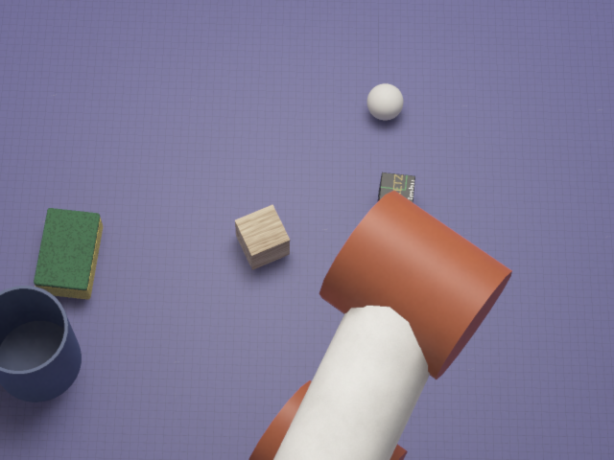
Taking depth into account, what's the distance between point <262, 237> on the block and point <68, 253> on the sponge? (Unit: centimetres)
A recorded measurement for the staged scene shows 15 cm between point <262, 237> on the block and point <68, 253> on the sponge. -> 15cm
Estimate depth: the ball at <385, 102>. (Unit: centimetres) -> 114.7cm
